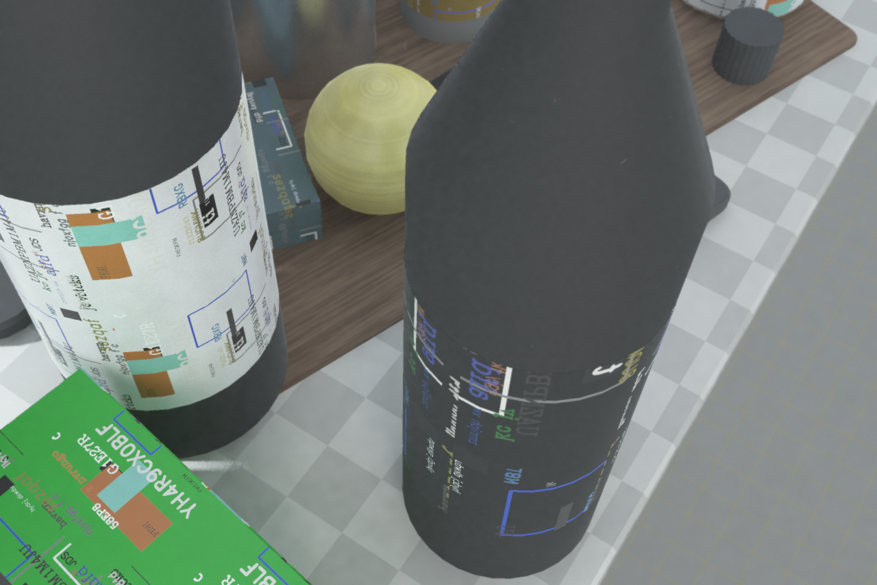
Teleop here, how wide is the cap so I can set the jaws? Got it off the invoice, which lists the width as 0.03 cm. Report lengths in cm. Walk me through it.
0.03 cm can't be right, so I'll go by the picture.
Distance from the camera: about 52.3 cm
Opposite edges: (719, 36), (776, 55)
Size in pixels = sqrt((776 - 719)^2 + (55 - 36)^2) = 60 px
Focal length: about 1030 px
Actual size = distance from the camera * size in pixels / focal length = 52.3 * 60 / 1030 = 3.0 cm
